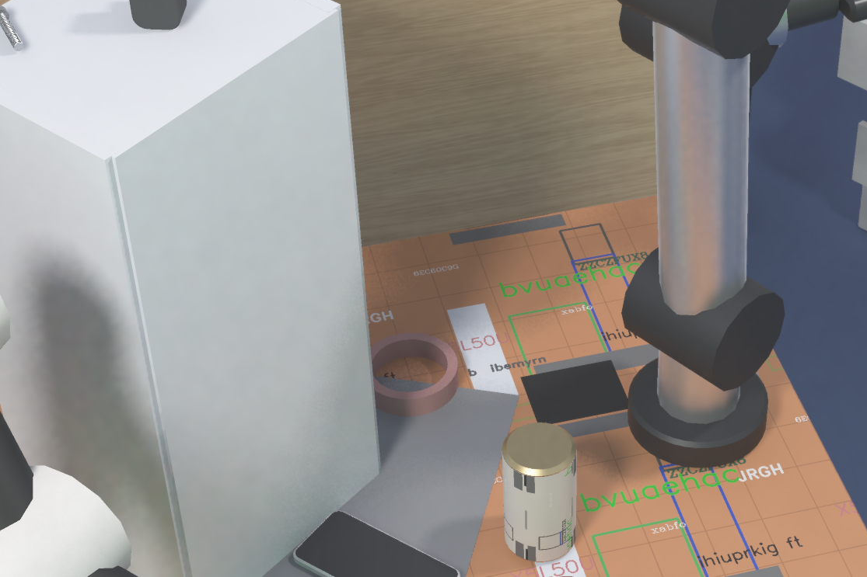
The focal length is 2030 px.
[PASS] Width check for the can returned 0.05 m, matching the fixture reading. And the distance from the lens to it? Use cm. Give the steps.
Real span = 5.0 cm (your figure)
Edge pixels: (503, 492), (575, 492)
Span in pixels = 575 - 503 = 72 px
Depth = focal length * real span / span in pixels = 2030 * 5.0 / 72 = 141.0 cm
